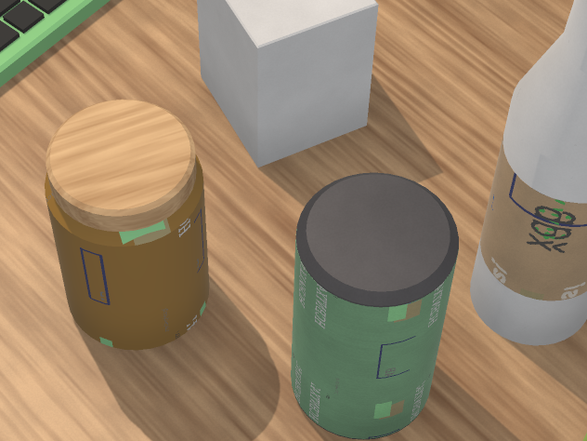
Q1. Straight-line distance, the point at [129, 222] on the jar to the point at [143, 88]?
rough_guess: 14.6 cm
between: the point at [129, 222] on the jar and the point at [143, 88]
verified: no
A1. 19.7 cm

